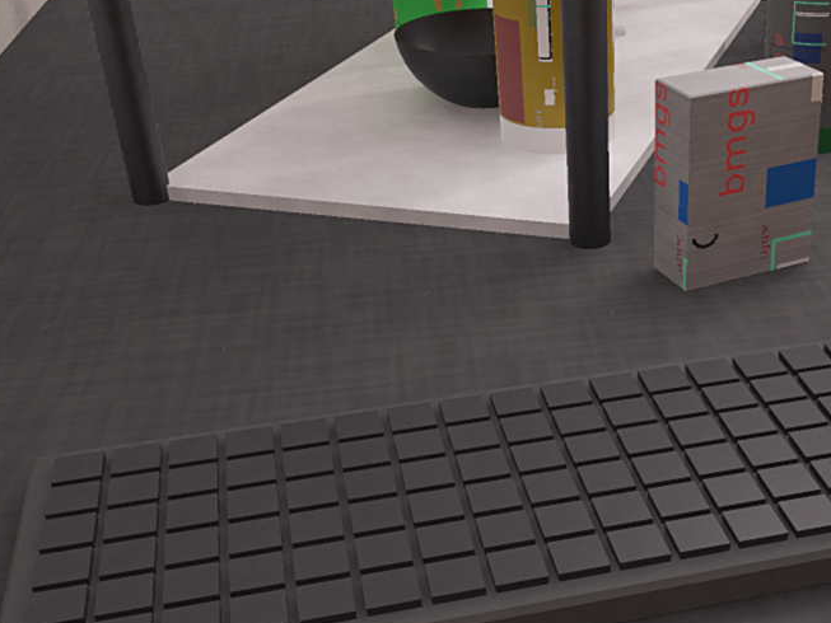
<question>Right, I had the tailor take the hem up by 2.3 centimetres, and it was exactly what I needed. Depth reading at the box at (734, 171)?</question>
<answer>Approx. 54.7 centimetres.</answer>
